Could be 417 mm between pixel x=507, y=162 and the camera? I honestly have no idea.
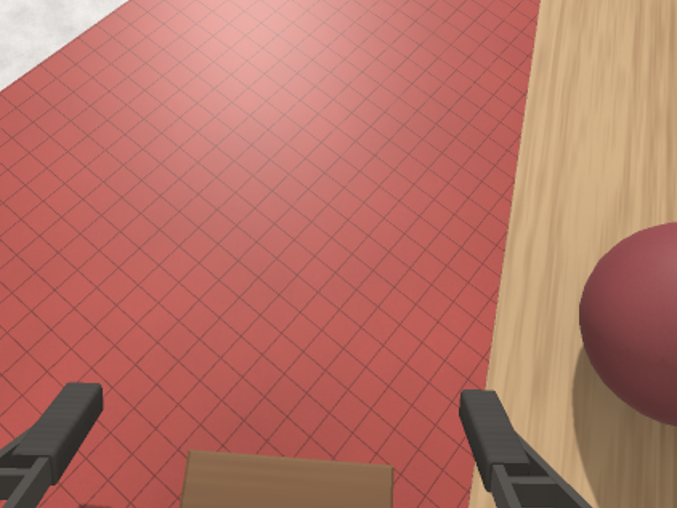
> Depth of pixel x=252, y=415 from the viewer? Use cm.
18.5 cm
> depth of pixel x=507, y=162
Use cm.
22.7 cm
